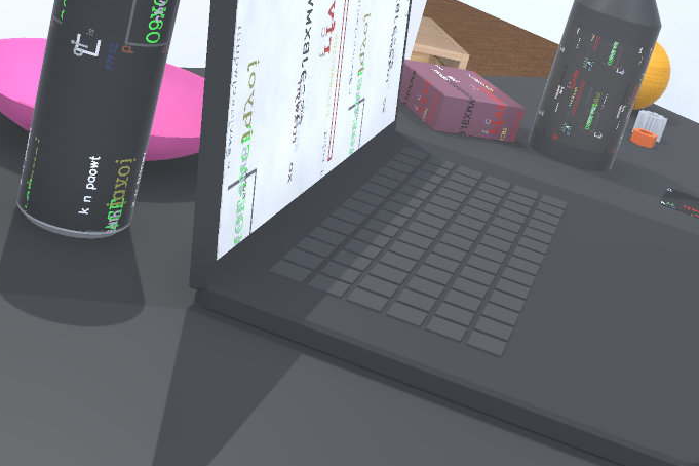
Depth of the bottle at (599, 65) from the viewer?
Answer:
88.1 centimeters.
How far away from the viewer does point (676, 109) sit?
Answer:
127.2 centimeters.
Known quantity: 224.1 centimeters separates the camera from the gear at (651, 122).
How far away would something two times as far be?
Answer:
448.2 centimeters.
